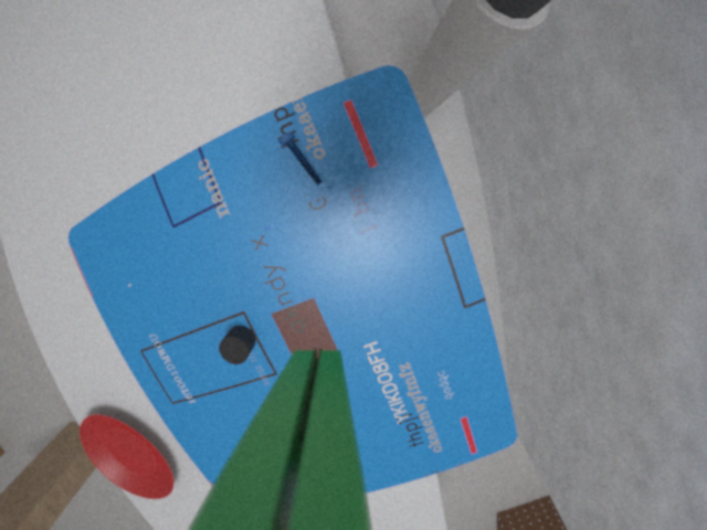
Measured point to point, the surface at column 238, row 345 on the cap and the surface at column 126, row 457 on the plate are 32.9 cm apart.
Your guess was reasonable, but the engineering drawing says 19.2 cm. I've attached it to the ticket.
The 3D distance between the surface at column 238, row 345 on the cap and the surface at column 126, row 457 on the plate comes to 19.2 cm.
